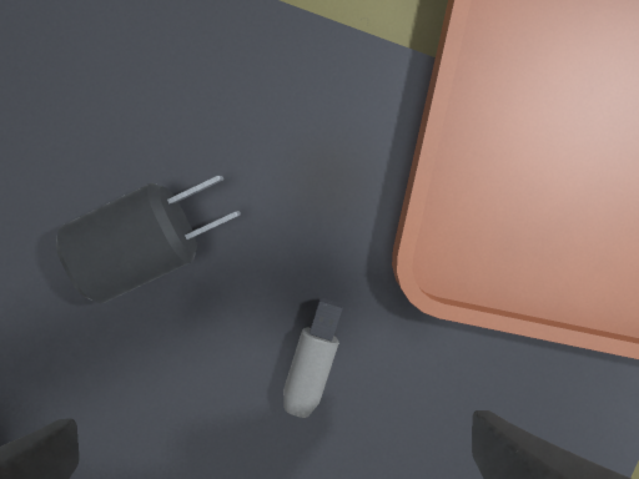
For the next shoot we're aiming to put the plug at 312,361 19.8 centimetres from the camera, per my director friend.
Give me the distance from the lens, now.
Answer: About 18.1 centimetres.
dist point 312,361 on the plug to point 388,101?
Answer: About 9.1 centimetres.
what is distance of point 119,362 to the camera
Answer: About 19.6 centimetres.
